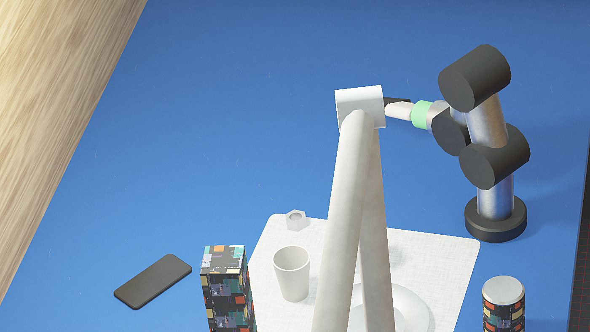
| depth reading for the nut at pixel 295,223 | 3.21 m |
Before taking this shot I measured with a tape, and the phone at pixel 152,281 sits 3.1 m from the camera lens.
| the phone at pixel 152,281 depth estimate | 3.1 m |
